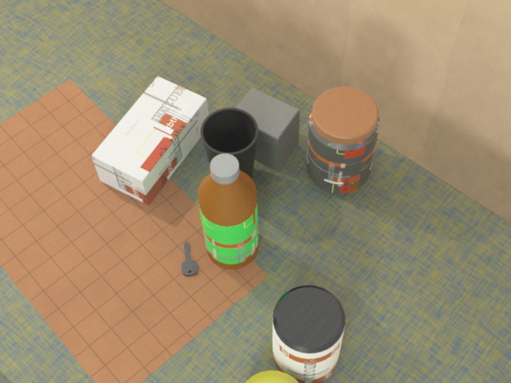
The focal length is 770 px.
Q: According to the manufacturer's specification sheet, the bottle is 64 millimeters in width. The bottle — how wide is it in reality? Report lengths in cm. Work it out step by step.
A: True size ≈ 6.4 cm (as stated)
There's nothing to calculate: the width is 6.4 cm.
